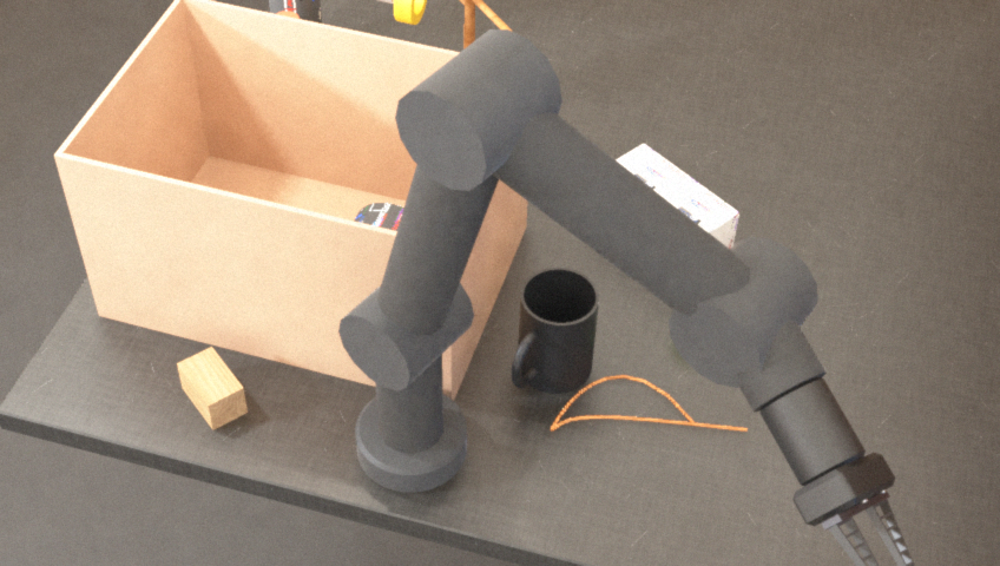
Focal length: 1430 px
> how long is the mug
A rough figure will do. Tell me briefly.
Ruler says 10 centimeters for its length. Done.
10 centimeters end to end.
